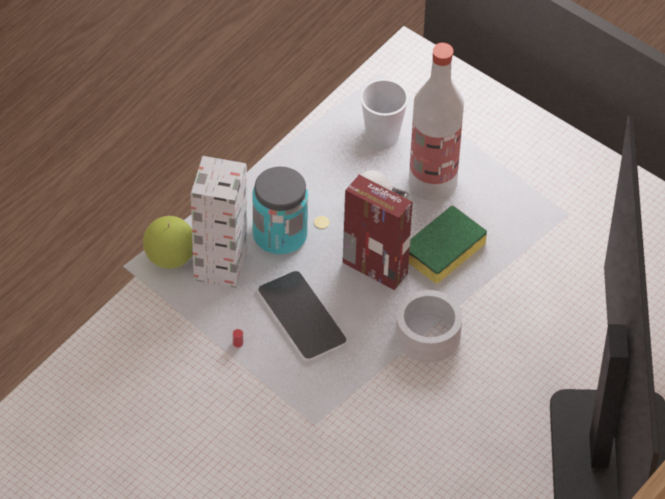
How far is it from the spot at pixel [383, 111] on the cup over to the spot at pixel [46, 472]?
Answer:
0.82 meters.
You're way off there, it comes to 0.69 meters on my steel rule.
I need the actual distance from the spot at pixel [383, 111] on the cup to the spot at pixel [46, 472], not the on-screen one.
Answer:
0.69 meters.
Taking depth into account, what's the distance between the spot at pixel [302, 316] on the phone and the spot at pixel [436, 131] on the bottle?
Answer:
0.29 meters.
